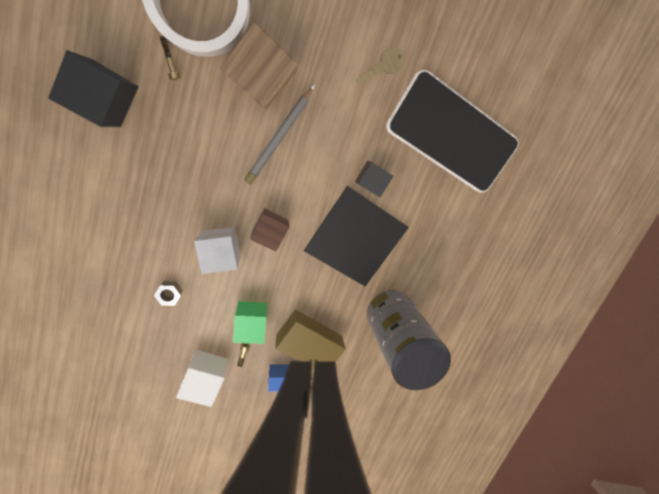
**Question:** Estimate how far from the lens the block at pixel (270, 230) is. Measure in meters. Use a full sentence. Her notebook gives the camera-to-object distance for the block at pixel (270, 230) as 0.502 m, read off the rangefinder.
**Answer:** The range from the camera to the block at pixel (270, 230) is 0.502 m.

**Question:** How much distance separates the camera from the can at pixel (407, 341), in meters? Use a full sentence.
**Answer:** The can at pixel (407, 341) has a depth from the camera of 0.471 m.

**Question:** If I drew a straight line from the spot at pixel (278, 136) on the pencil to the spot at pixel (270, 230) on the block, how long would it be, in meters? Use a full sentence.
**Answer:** From the spot at pixel (278, 136) on the pencil to the spot at pixel (270, 230) on the block it is 0.132 m.

